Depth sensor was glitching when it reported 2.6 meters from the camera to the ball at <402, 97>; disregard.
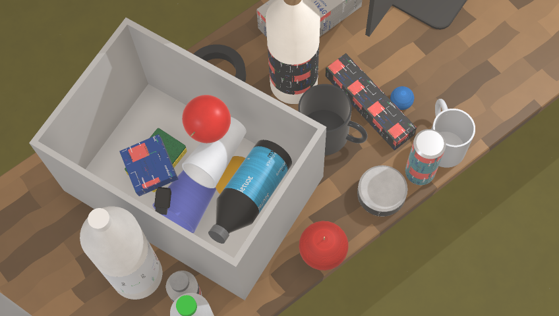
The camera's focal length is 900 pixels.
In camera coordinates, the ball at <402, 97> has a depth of 1.6 meters.
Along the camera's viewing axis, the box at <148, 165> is 1.5 meters out.
